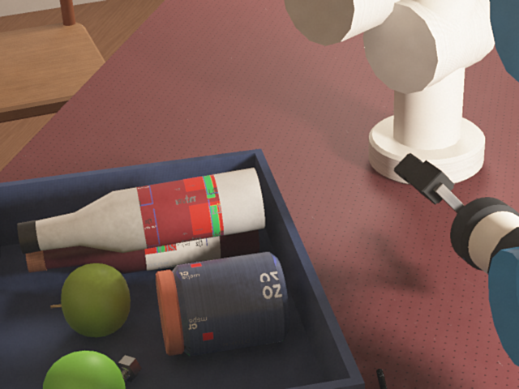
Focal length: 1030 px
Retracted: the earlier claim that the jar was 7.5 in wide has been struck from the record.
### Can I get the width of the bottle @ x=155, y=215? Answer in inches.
2.3

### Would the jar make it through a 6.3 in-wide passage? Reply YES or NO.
YES.

